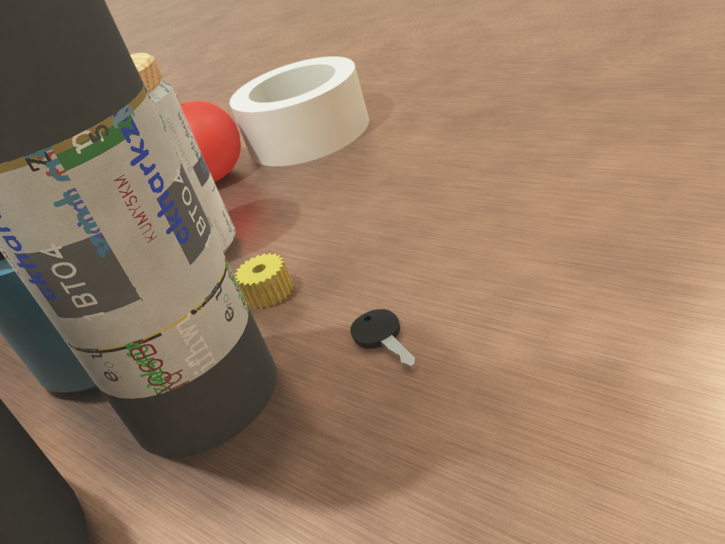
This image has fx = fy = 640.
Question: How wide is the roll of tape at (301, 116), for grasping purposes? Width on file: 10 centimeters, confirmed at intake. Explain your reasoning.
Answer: Actual size ≈ 10.0 cm, as given
There's nothing to calculate: the width is 10.0 cm.
